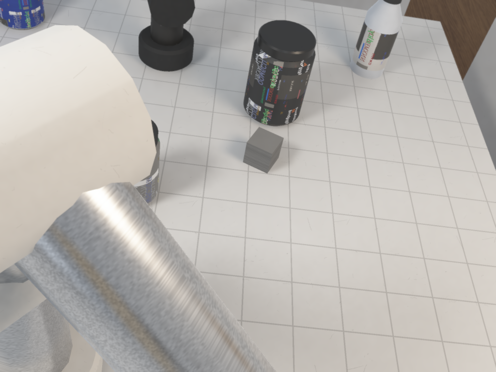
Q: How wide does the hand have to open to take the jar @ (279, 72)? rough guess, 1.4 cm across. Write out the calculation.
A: Depth ≈ 72.5 cm
Opposite edges: (250, 65), (308, 80)
Apparent size = √((308 - 250)² + (80 - 65)²) = 60 px
Focal length ≈ 570 px
Real size = depth · apparent size / focal length = 72.5 · 60 / 570 = 7.6 cm
